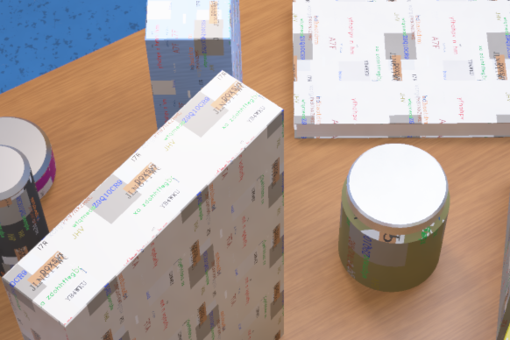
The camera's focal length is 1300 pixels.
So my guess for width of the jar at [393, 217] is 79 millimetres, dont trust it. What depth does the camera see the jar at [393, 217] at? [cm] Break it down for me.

True span ≈ 8.4 cm
Endpoints: (340, 214), (446, 221)
Apparent span = √((446 − 340)² + (221 − 214)²) = 106 px
Depth = focal length × true span ÷ apparent span = 1300 × 8.4 ÷ 106 = 103.0 cm
